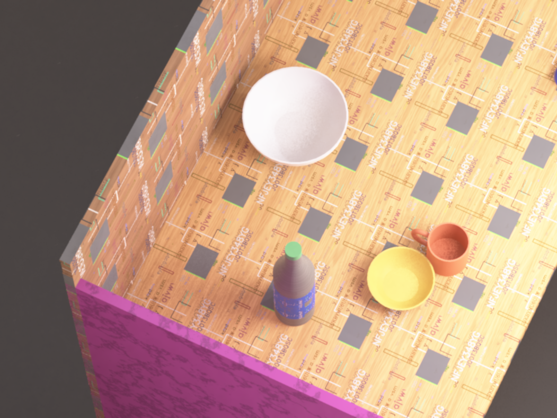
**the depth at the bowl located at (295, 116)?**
Approximately 5.44 meters

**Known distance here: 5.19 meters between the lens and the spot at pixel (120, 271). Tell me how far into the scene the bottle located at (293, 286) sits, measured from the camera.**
Approximately 5.11 meters

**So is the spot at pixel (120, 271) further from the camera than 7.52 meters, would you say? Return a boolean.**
False

